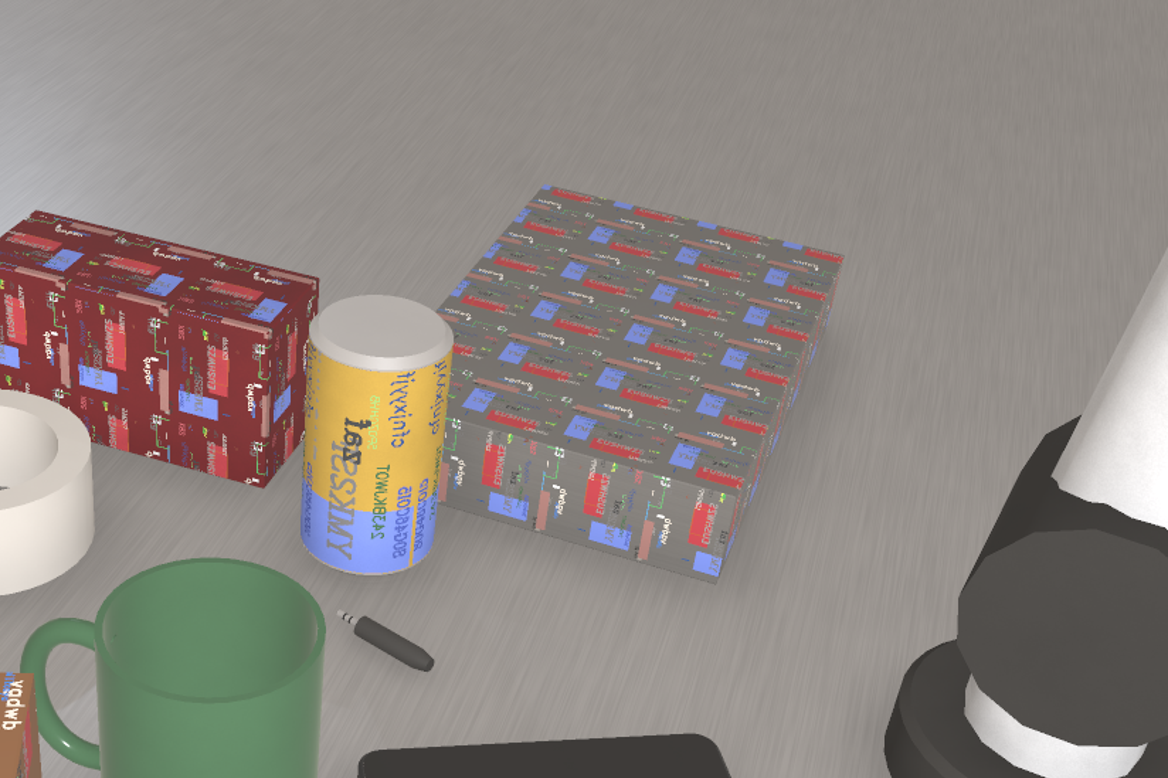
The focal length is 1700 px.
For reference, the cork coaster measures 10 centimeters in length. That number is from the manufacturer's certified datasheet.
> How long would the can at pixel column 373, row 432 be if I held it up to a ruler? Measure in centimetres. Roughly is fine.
~13 centimeters.
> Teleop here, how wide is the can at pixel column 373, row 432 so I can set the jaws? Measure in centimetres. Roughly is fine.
~6 centimeters.
